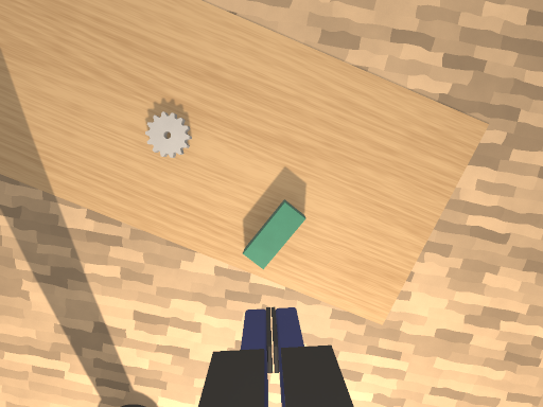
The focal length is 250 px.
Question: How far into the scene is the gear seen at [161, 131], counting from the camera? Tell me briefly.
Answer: Looks like 27.7 centimeters.

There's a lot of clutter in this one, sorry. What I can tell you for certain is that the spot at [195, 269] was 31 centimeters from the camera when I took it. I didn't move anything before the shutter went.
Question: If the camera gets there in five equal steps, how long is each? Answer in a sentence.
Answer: That would be 6.2 centimeters.

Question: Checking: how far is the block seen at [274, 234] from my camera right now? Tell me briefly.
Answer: 27.9 centimeters.

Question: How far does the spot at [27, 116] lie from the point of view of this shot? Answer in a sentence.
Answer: The camera is 28.6 centimeters from the spot at [27, 116].

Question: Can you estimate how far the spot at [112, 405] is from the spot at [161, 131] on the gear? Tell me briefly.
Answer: 37 centimeters

